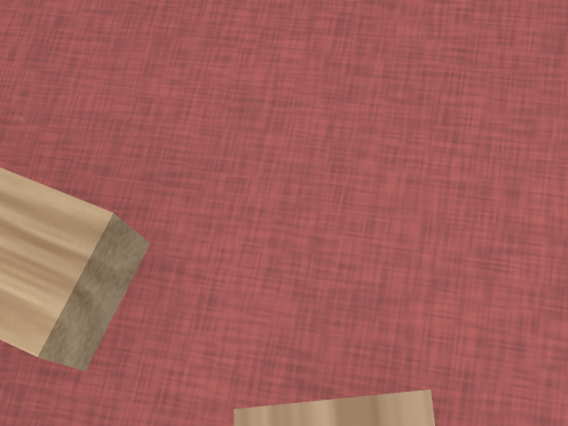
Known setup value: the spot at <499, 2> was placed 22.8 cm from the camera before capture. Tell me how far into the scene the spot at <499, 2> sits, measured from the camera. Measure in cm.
22.8
